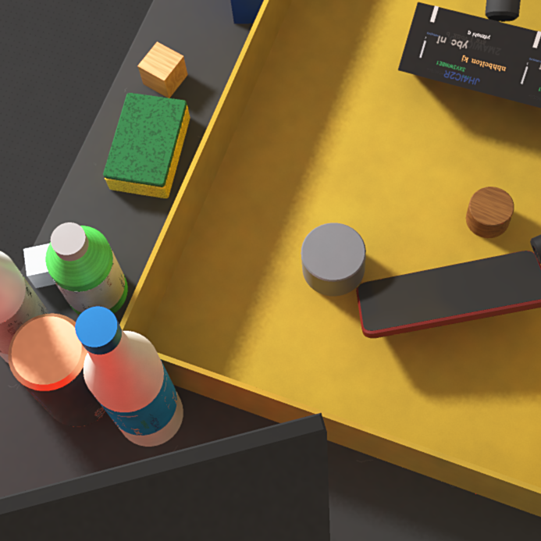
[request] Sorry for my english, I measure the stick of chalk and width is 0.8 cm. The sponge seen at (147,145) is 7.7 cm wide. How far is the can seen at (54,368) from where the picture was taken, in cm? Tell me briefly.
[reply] Seen from the camera, the can seen at (54,368) lies at a depth of 98.1 cm.
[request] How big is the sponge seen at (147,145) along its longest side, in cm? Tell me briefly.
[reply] The longest visible dimension of the sponge seen at (147,145) is 11.6 cm.
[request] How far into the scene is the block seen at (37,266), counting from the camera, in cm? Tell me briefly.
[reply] The range from the camera to the block seen at (37,266) is 114.1 cm.
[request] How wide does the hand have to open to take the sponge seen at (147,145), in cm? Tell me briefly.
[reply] The sponge seen at (147,145) measures 7.7 cm across.
